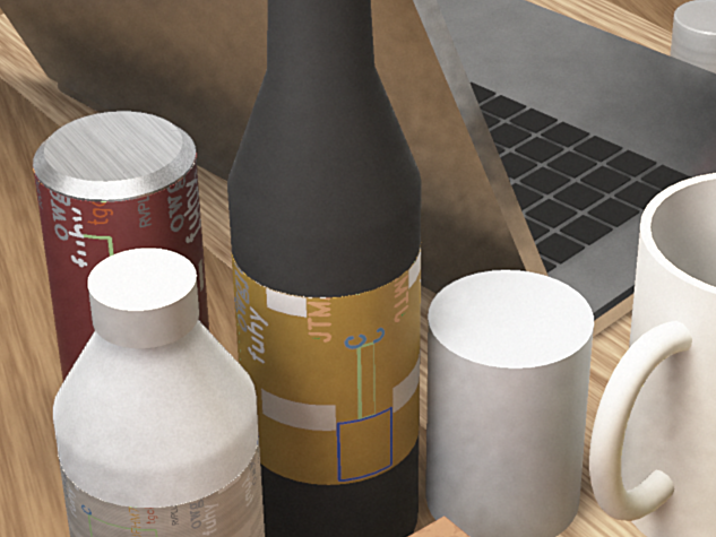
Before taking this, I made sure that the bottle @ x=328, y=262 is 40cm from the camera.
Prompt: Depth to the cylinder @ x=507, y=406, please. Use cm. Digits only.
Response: 43.5

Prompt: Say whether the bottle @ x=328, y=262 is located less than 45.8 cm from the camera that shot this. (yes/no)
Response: Yes

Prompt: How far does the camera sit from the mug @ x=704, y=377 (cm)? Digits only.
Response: 42.6

